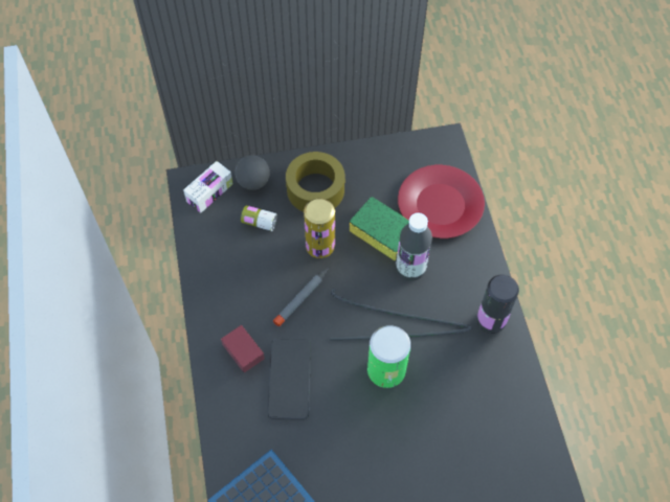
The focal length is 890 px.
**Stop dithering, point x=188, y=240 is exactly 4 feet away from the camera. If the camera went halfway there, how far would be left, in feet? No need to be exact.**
2

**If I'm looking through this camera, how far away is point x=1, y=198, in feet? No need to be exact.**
7

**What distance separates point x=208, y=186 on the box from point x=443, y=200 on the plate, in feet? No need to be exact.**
1

